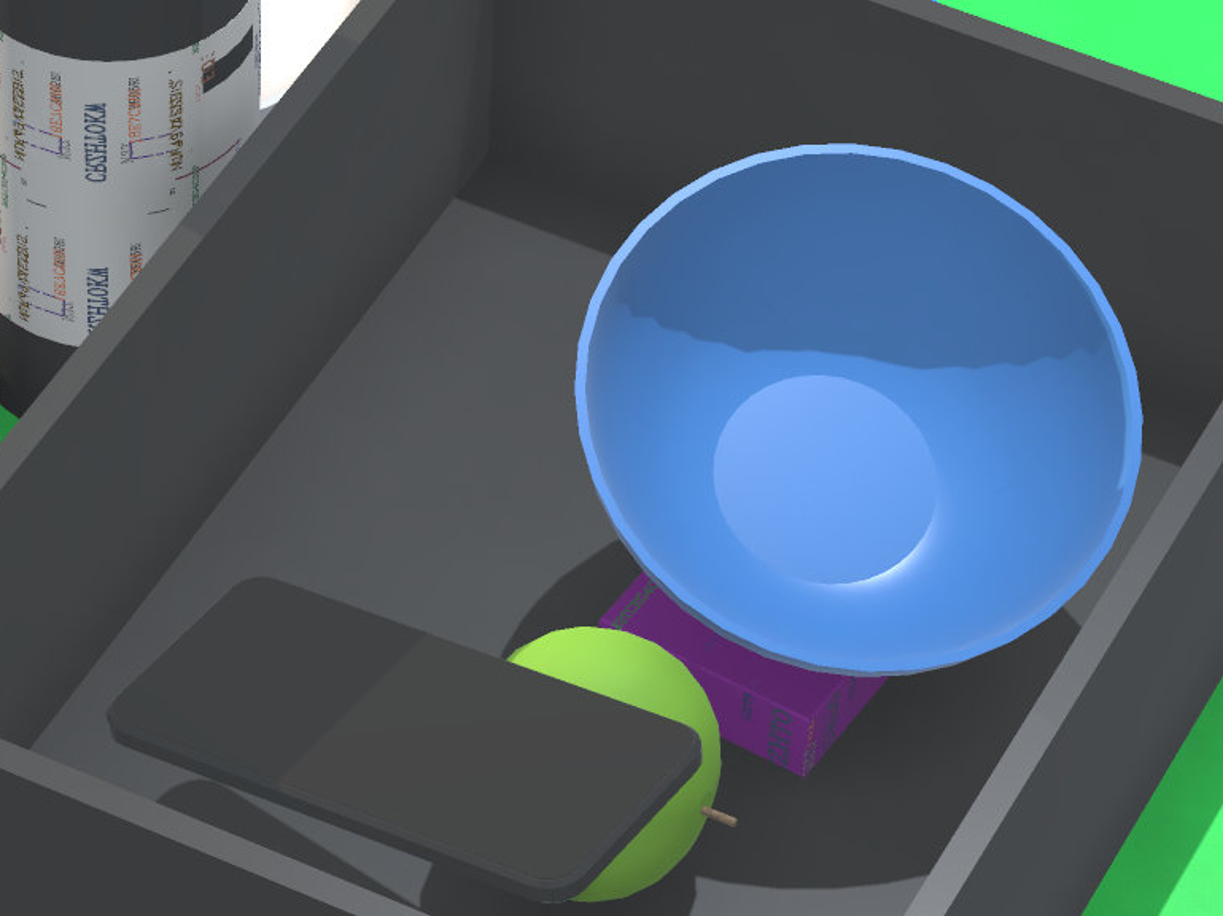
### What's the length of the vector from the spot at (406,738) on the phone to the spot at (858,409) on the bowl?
0.21 m

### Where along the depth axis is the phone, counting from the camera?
1.75 m

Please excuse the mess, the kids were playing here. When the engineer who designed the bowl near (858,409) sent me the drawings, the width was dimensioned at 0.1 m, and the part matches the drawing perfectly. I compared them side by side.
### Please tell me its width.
0.1 m

